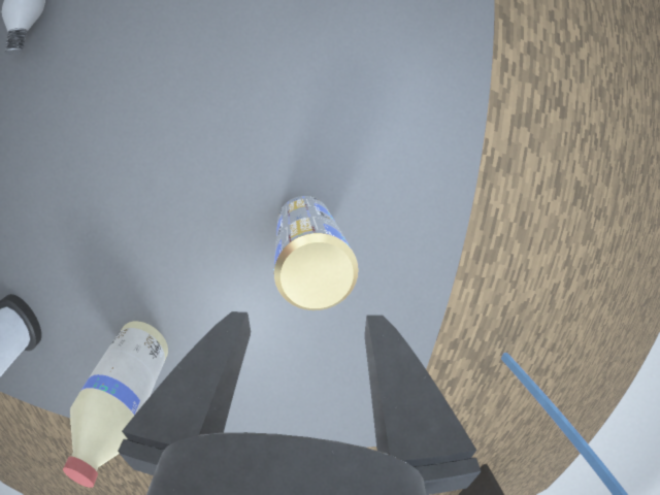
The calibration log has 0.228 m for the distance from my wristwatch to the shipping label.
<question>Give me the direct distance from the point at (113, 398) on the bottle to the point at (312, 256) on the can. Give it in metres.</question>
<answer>approx. 0.233 m</answer>
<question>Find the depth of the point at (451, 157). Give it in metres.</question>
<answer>approx. 0.313 m</answer>
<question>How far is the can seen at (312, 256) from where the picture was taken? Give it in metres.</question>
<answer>approx. 0.185 m</answer>
